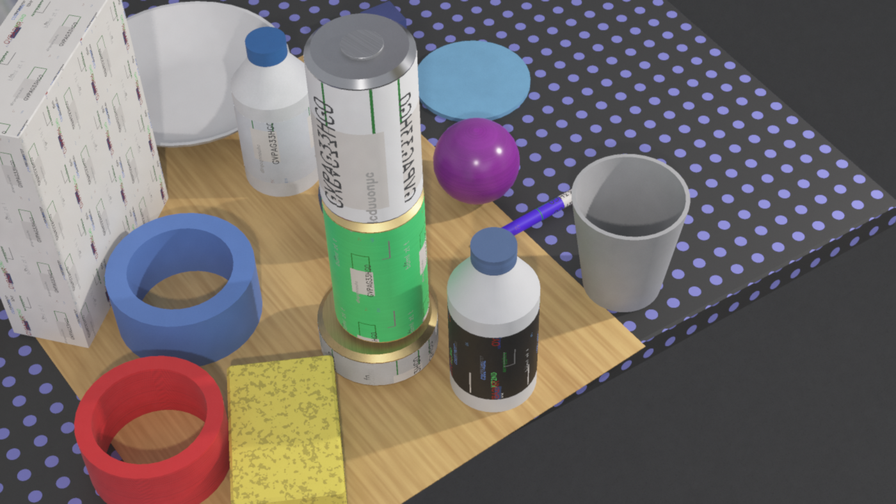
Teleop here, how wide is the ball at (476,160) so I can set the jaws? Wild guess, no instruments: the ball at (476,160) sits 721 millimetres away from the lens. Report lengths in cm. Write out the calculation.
Depth ~ 112.8 cm
Endpoints: (433, 161), (519, 161)
Span in the image = 519 - 433 = 86 px
Focal length ~ 1490 px
True span = depth * span in the image / focal length = 112.8 * 86 / 1490 = 6.5 cm
